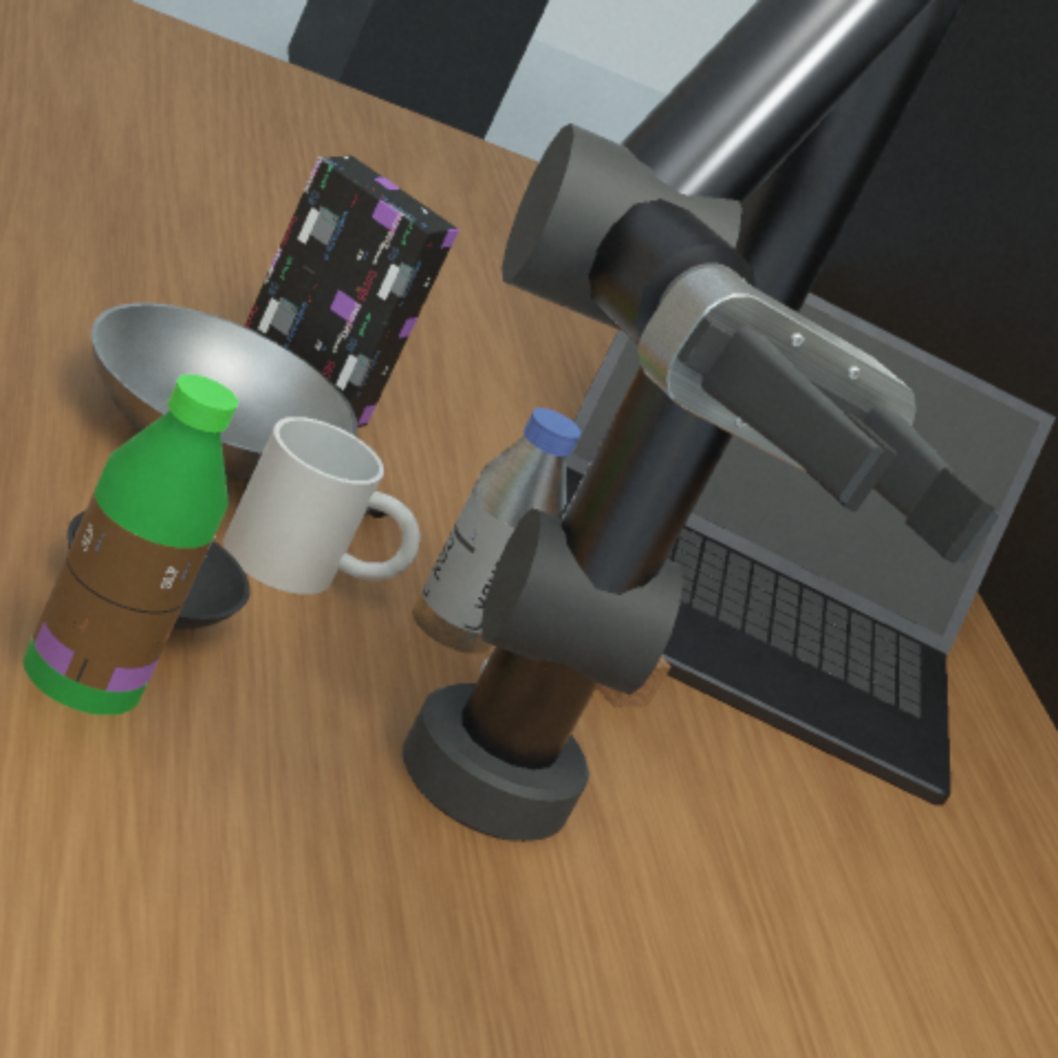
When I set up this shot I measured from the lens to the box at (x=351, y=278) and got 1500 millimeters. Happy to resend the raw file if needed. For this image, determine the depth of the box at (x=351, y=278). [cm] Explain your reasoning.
Depth = 150.0 cm (your figure)
Answer: 150.0 cm
